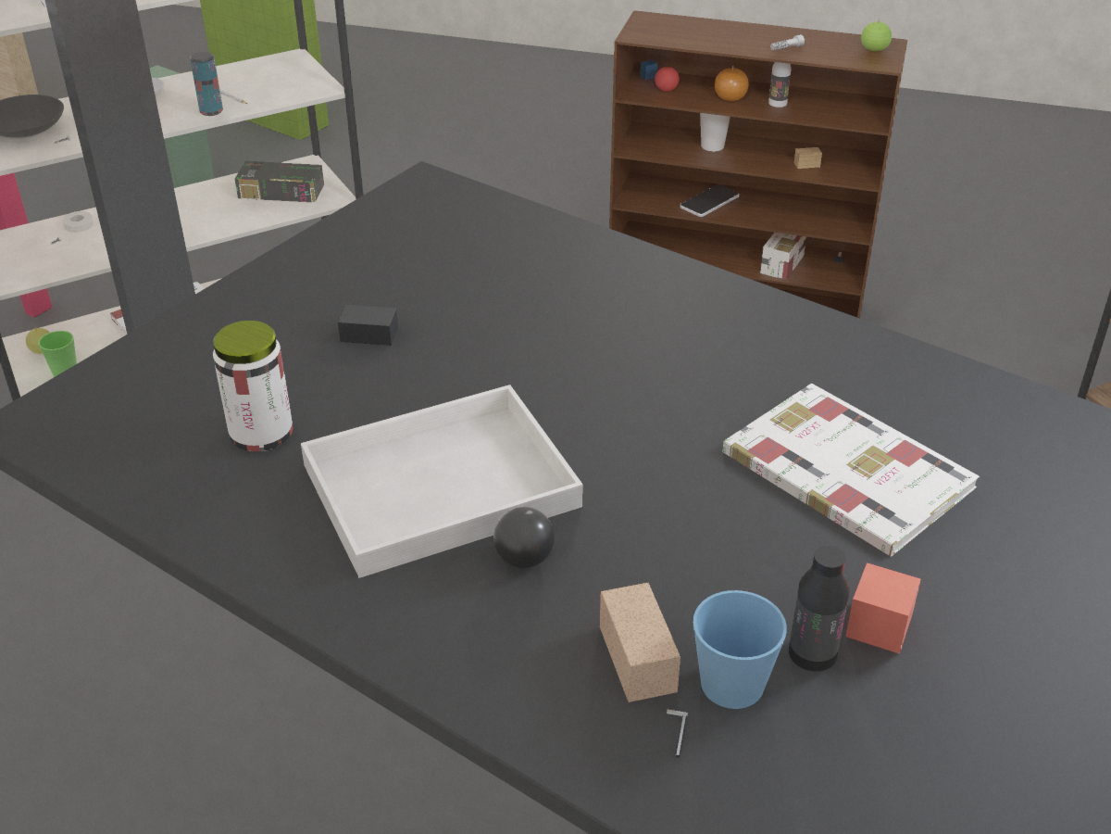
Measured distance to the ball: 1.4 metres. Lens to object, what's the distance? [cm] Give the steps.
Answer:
Depth = 140.0 cm (from the question)
No estimate is needed, so the answer is 140.0 cm.
